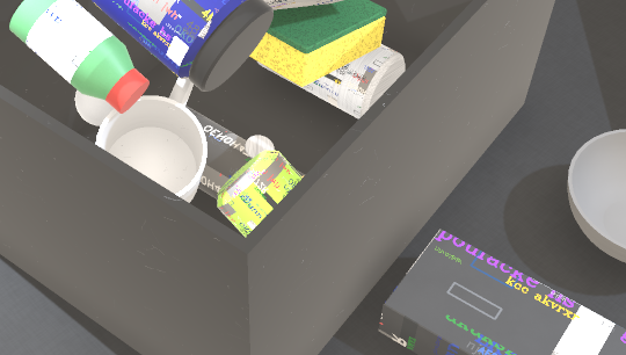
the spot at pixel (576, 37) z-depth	0.944m.
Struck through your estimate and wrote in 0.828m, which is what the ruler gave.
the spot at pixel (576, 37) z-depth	0.828m.
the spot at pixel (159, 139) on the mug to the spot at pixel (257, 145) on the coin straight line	0.068m.
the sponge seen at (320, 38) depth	0.657m.
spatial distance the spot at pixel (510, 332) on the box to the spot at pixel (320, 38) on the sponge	0.23m.
